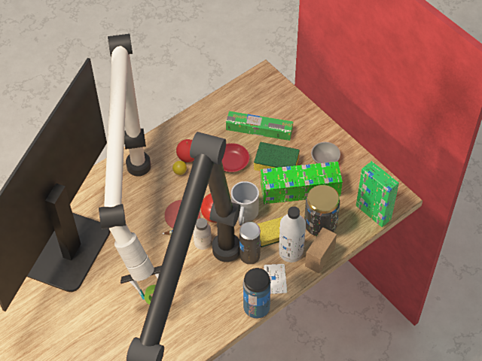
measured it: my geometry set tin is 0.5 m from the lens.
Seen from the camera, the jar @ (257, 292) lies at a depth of 2.4 m.
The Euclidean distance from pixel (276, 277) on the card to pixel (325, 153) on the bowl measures 0.4 m.
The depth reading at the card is 2.5 m.
